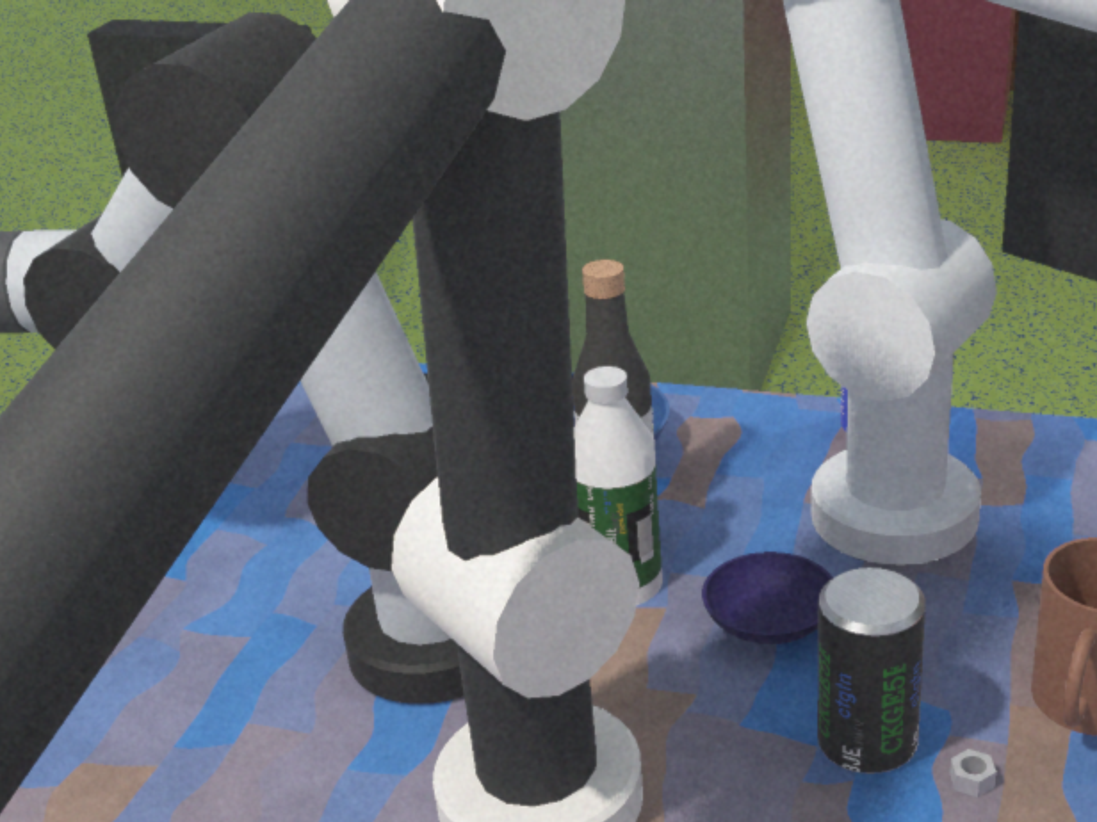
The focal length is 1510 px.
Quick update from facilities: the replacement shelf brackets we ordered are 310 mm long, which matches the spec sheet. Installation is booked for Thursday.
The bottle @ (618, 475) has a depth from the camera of 1074 mm.
